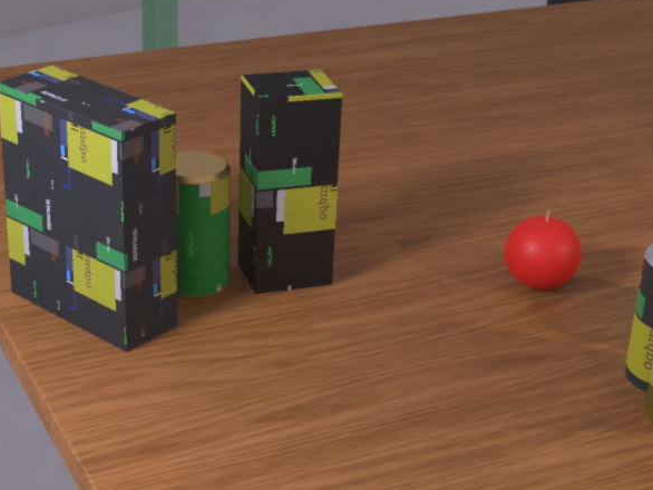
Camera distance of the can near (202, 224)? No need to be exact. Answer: 125cm
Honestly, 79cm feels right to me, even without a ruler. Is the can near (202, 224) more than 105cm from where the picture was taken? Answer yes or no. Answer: yes
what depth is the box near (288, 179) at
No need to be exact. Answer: 126cm
